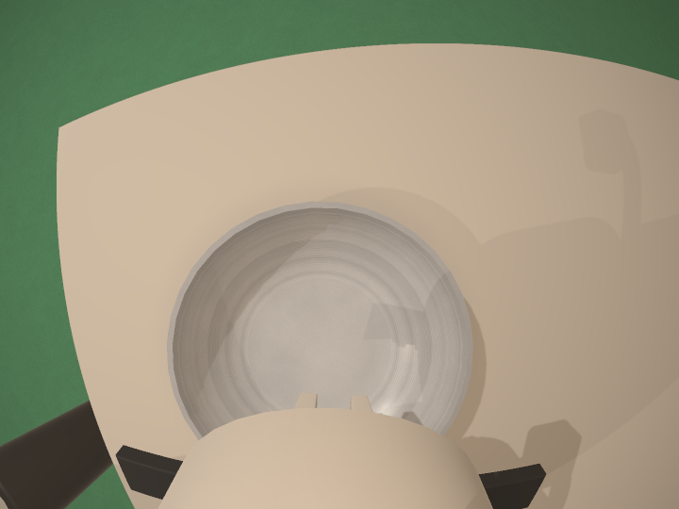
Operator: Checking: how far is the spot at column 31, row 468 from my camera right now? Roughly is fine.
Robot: ~17cm
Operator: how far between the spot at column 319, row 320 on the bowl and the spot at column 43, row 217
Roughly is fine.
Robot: ~110cm
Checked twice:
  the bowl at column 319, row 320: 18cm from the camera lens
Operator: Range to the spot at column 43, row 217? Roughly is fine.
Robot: ~77cm
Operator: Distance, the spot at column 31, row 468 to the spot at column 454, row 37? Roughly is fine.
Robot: ~141cm
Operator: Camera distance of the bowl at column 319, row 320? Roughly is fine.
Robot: 18cm
